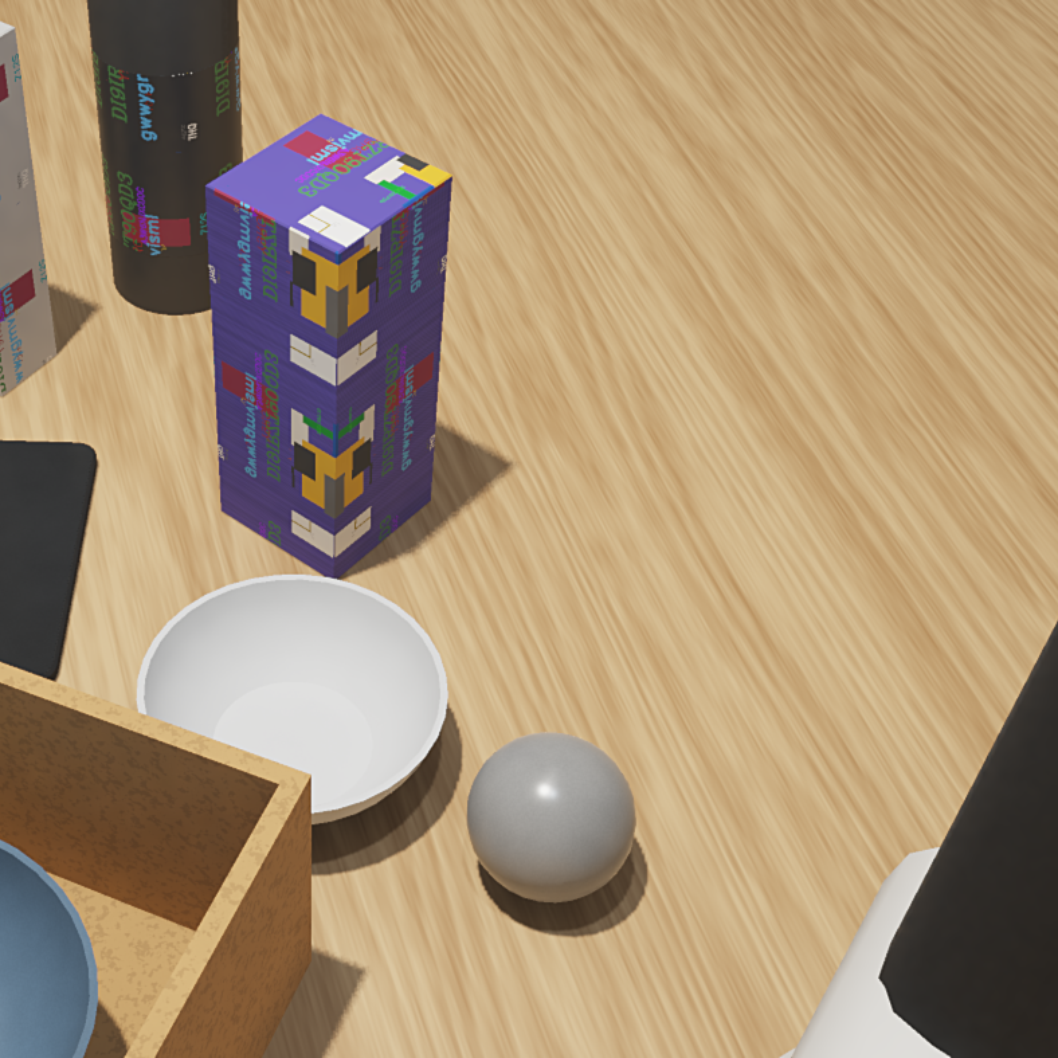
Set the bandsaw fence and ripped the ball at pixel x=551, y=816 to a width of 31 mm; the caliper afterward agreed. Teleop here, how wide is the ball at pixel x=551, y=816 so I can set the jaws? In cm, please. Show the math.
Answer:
Real size ≈ 3.1 cm (your figure)
There's nothing to calculate: the width is 3.1 cm.
